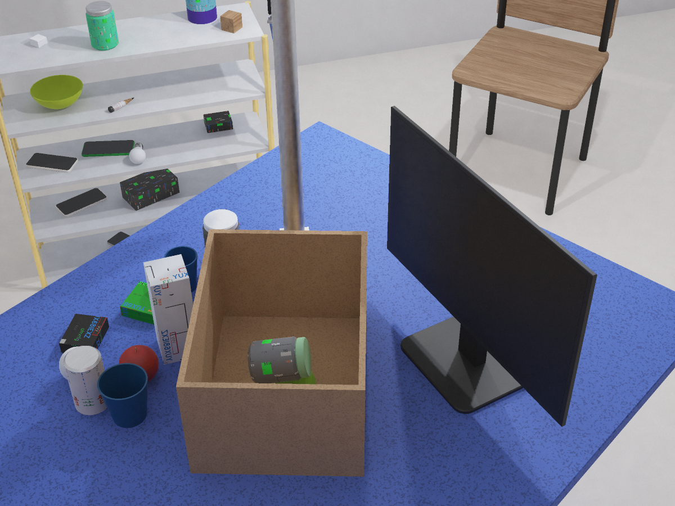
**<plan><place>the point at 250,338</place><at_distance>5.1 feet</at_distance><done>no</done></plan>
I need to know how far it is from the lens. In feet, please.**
6.4 feet

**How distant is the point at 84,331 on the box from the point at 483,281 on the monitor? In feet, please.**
2.6 feet

